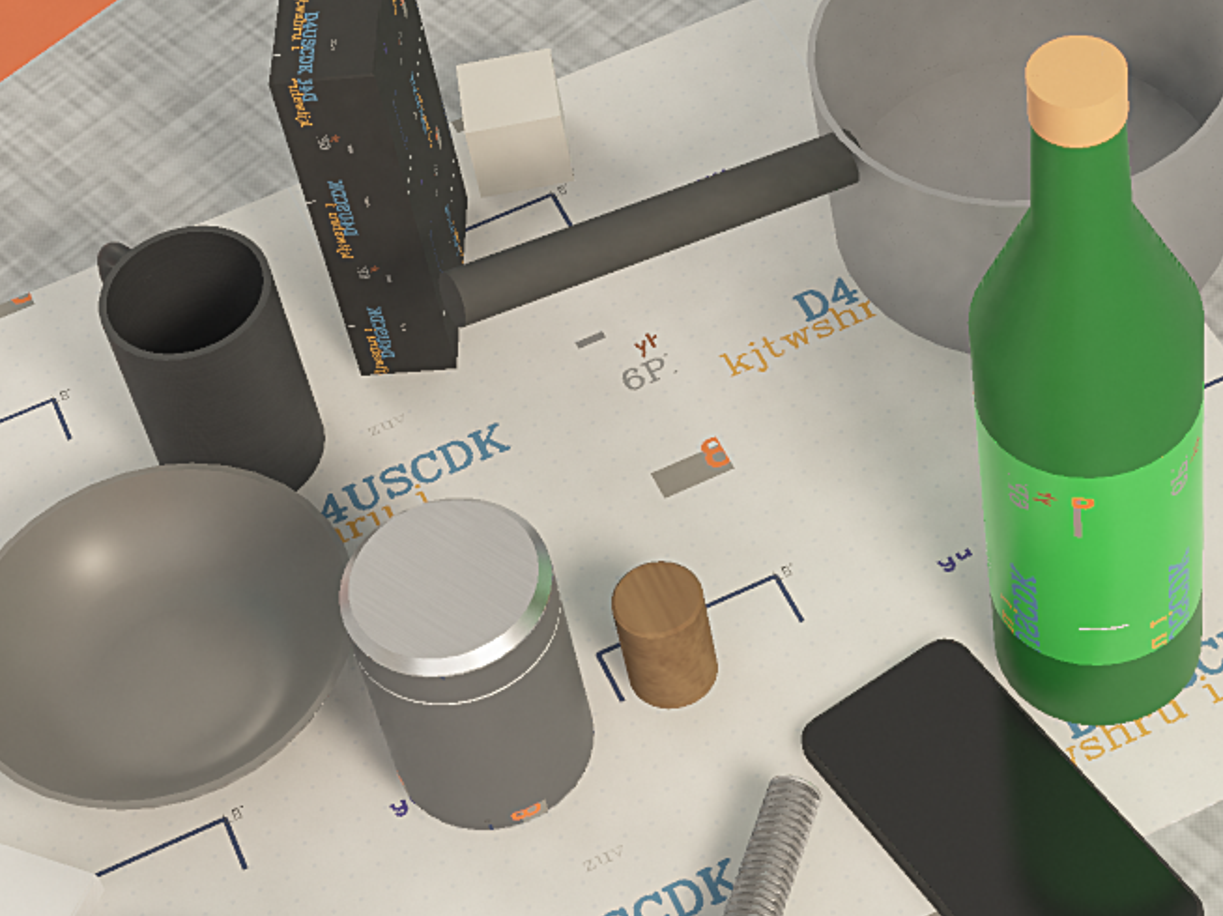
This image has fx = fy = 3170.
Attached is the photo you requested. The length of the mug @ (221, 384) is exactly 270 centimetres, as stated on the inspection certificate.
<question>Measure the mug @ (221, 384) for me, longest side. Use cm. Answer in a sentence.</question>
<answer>I think there's been a mix-up: it looks like 9.6 centimetres, not 270 centimetres.</answer>
